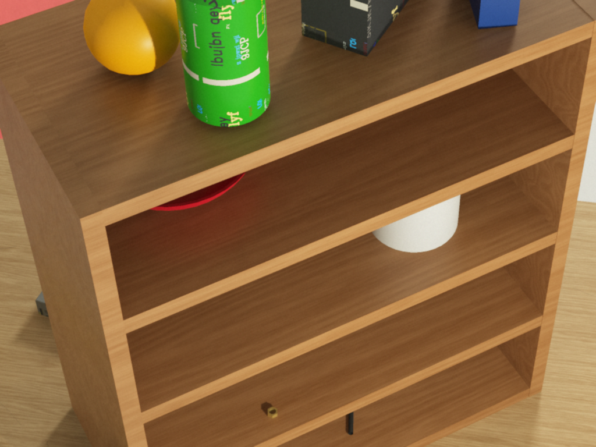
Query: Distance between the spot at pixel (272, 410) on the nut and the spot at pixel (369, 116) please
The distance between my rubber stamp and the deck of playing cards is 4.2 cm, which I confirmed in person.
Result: About 40 cm.
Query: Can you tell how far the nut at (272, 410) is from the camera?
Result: 137.8 cm from the camera.
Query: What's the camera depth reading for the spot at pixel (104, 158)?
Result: The spot at pixel (104, 158) sits about 105.9 cm away.
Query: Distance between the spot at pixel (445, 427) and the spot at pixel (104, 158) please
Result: Looks like 62.1 cm.
